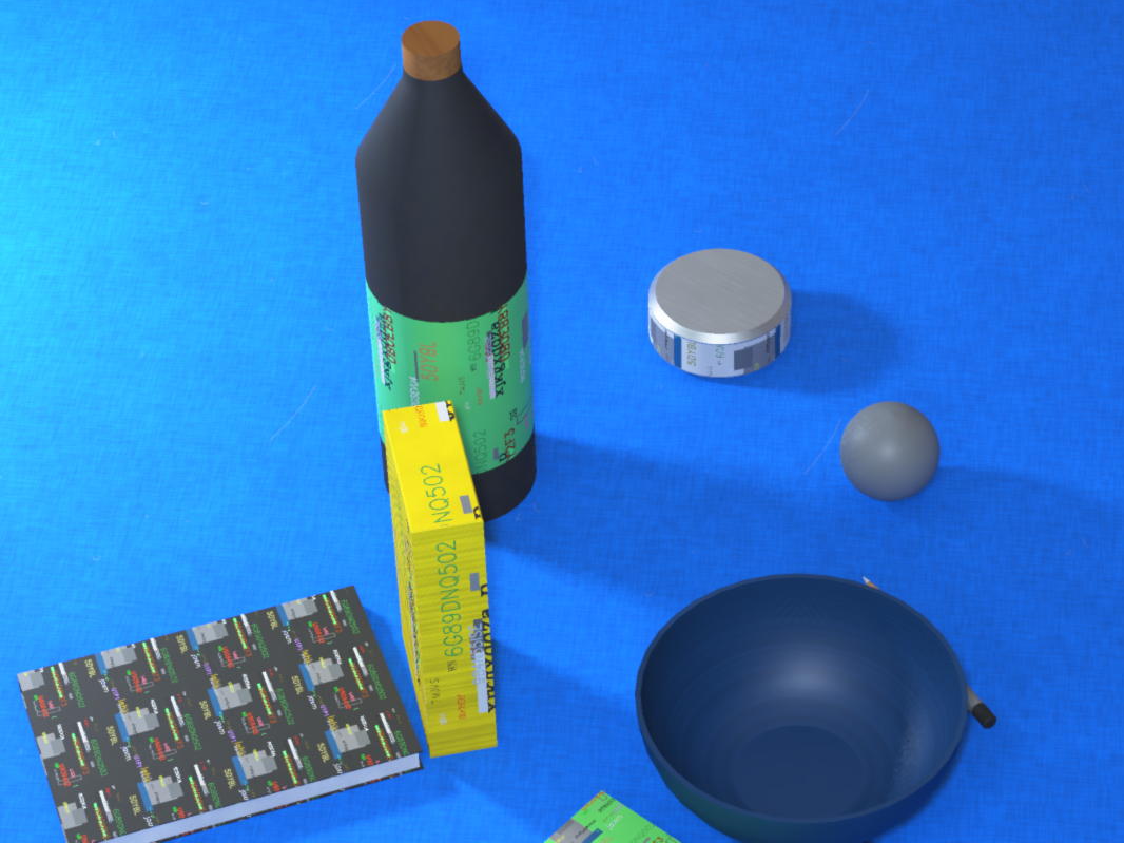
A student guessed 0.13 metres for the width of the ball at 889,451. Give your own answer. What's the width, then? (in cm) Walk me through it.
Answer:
Distance ≈ 187.3 cm
Edge pixels: (854, 486), (925, 415)
Span in the image = √((925 − 854)² + (486 − 415)²) = 100 px
Focal length ≈ 3330 px
Real span = distance × span in the image / focal length = 187.3 × 100 / 3330 = 5.6 cm
